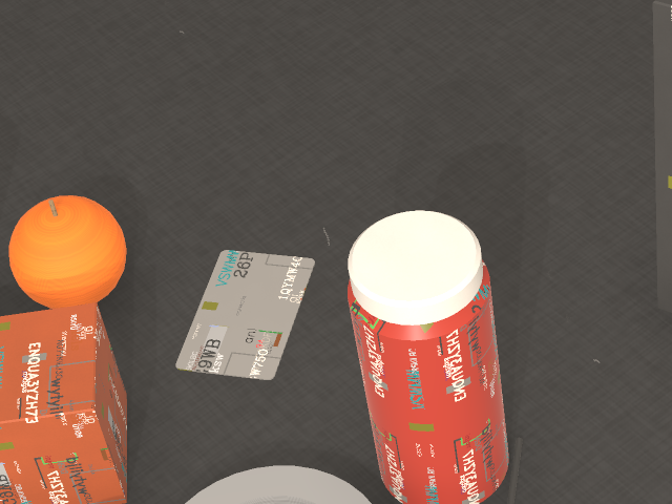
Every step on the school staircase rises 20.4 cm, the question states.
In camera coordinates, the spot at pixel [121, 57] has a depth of 119 cm.
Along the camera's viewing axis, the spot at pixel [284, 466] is 92.2 cm out.
